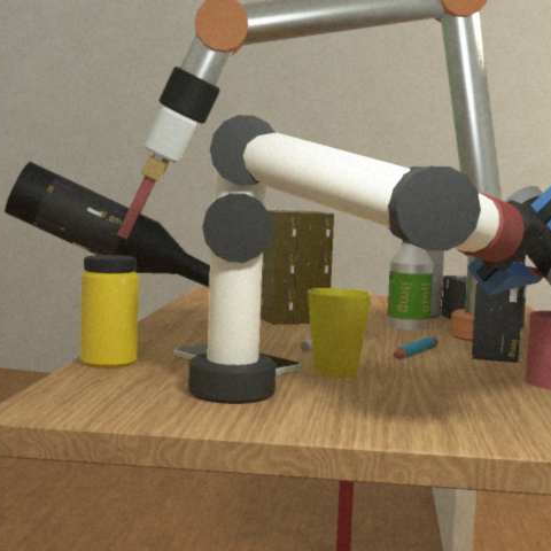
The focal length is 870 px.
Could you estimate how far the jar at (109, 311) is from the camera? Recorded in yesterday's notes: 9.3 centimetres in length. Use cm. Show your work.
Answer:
Real span = 9.3 cm, as given
Opposite edges: (109, 255), (109, 367)
Span in the image = 367 - 255 = 112 px
Depth = focal length * real span / span in the image = 870 * 9.3 / 112 = 72.2 cm
